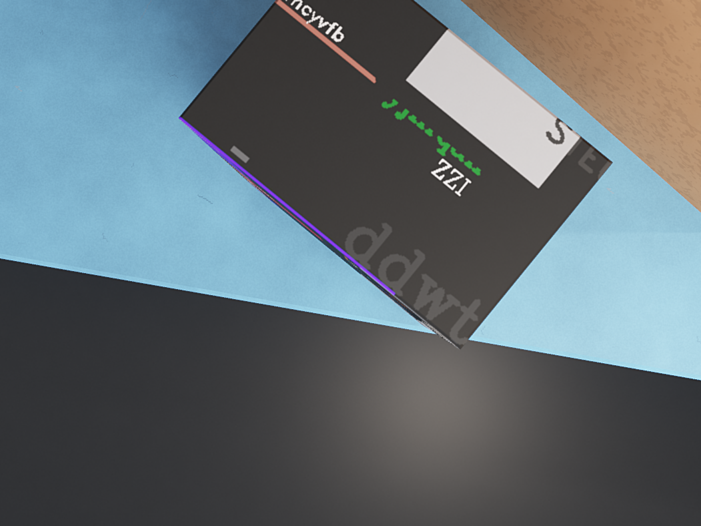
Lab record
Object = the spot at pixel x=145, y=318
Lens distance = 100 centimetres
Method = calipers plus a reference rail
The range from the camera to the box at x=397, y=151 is 22 centimetres.
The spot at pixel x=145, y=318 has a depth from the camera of 100 centimetres.
